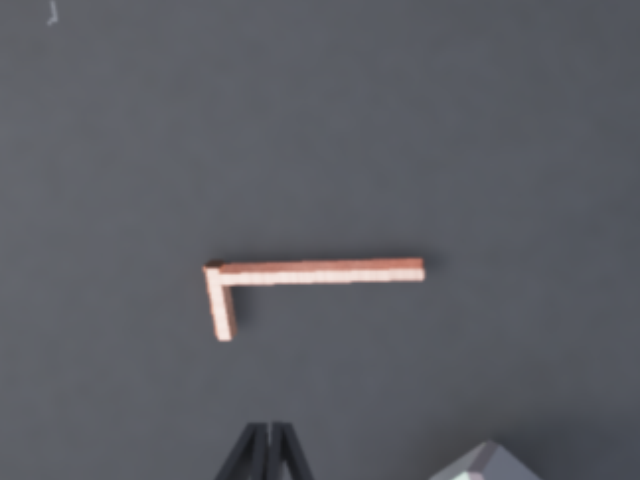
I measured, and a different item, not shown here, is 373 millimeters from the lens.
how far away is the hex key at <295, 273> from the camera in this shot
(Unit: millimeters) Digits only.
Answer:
147
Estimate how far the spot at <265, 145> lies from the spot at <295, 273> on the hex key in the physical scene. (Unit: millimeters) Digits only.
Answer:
26
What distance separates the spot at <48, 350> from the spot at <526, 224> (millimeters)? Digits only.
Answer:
107
